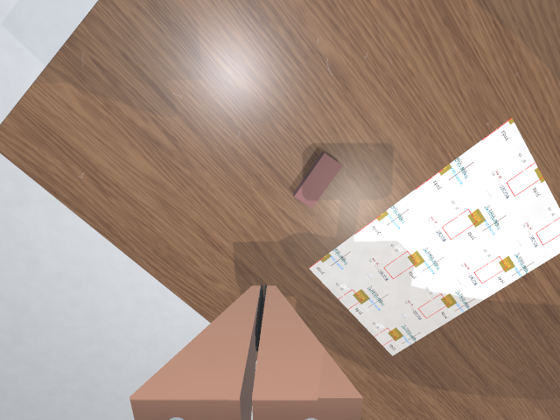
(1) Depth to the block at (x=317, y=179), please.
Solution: The block at (x=317, y=179) sits about 32.3 cm away.
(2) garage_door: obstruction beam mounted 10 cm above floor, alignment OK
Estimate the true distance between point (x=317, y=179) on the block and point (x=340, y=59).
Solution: I'd say 12.9 cm.
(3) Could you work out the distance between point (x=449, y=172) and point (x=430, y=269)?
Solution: My estimate is 13.4 cm.
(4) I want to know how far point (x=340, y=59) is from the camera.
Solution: I'd estimate 29.5 cm.
